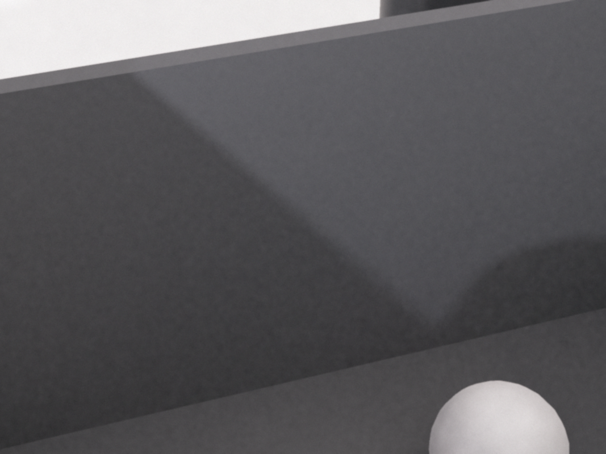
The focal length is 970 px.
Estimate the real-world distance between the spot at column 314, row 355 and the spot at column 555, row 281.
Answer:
Roughly 0.144 metres.
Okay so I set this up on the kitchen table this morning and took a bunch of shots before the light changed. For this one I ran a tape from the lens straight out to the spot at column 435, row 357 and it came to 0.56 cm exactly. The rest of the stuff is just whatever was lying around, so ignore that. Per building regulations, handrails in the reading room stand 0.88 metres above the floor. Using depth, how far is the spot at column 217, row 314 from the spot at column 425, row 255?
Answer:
Roughly 0.113 metres.
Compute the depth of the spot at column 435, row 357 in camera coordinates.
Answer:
It looks closer to 0.557 metres, so I'd double-check that 0.56 cm.
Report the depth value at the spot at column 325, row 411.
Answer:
Roughly 0.53 metres.
